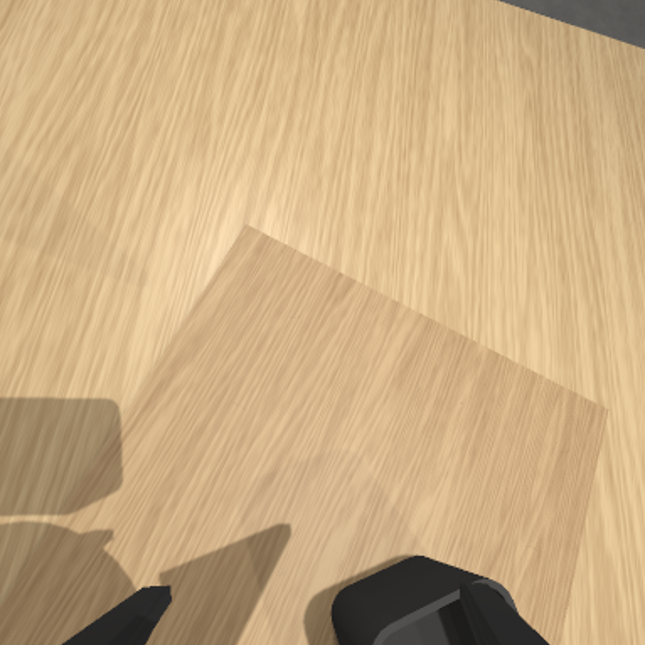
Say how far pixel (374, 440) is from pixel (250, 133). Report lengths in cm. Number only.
23
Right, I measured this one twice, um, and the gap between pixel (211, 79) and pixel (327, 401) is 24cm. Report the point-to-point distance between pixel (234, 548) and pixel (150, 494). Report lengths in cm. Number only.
5
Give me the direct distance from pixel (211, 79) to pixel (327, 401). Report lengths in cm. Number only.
24
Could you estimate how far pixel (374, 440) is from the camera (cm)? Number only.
27
